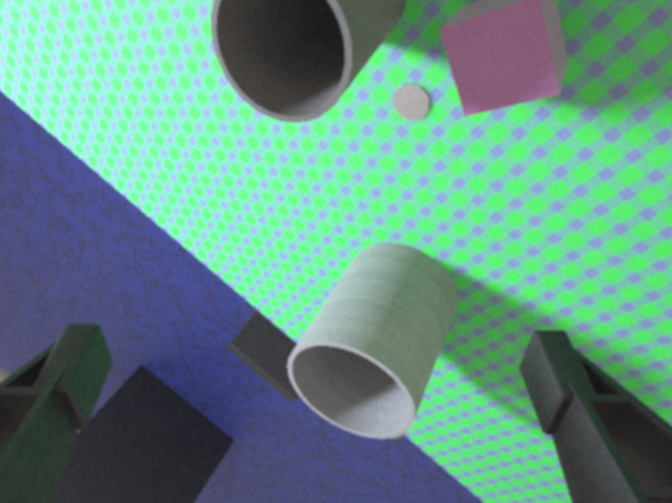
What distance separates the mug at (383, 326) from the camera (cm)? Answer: 31.7 centimeters.
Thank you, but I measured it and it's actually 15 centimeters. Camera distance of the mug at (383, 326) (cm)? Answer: 15 centimeters.
